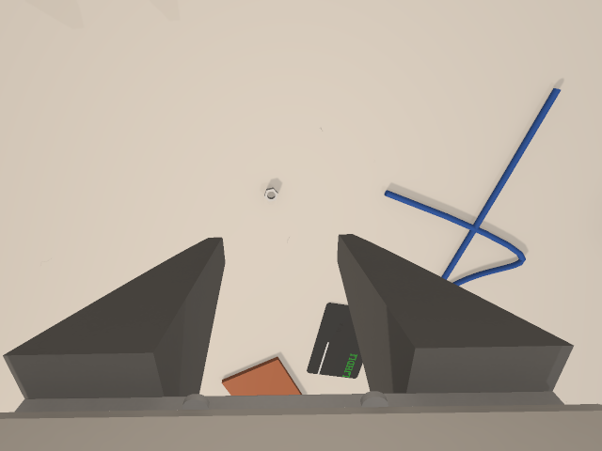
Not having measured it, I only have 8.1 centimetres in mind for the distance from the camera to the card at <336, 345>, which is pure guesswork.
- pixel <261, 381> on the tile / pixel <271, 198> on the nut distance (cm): 19.1
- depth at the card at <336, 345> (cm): 31.6
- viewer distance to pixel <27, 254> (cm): 24.6
